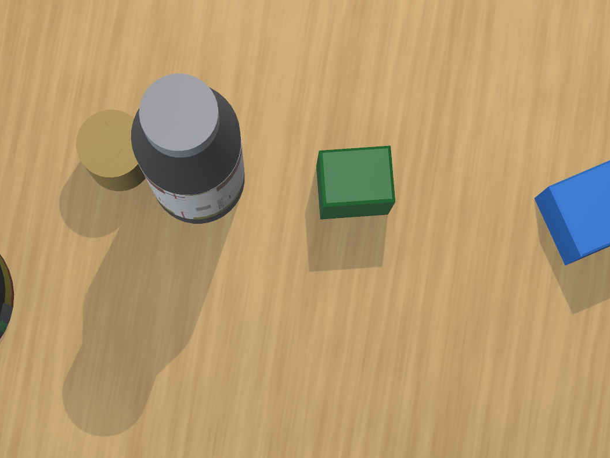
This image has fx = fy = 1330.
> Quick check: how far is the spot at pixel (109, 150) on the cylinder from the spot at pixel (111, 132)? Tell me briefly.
I'd say 0.009 metres.
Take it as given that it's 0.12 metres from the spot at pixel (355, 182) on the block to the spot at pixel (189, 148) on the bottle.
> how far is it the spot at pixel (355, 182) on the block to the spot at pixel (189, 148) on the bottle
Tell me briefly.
You said it's 0.12 metres.
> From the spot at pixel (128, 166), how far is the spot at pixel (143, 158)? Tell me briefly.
Straight line: 0.069 metres.
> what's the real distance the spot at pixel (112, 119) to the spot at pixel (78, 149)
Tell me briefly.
It comes to 0.021 metres.
